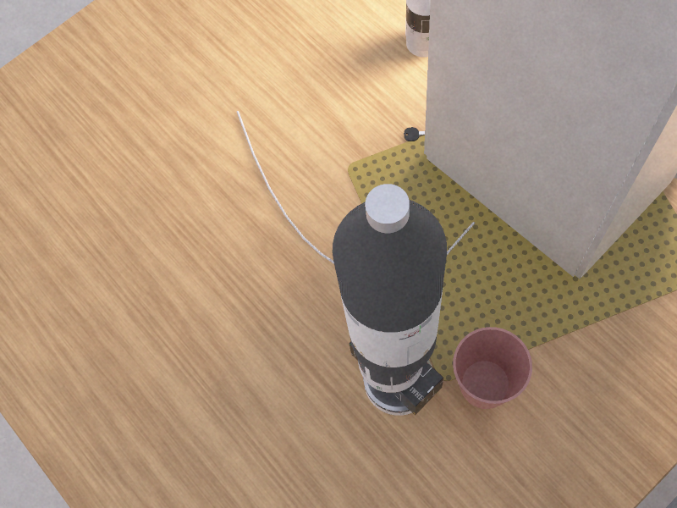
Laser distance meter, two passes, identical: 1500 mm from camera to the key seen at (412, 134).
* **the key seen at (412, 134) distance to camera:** 1500 mm
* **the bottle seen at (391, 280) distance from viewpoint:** 784 mm
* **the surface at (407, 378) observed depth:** 1154 mm
